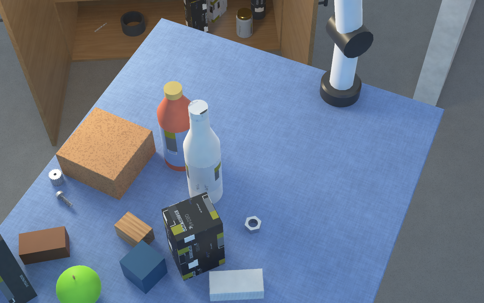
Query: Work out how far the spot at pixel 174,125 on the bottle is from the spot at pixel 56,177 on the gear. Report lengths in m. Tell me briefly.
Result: About 0.245 m apart.
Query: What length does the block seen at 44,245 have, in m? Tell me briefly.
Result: 0.08 m.
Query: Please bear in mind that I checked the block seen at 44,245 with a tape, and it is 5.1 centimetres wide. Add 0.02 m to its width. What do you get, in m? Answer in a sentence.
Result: That would be 0.071 m.
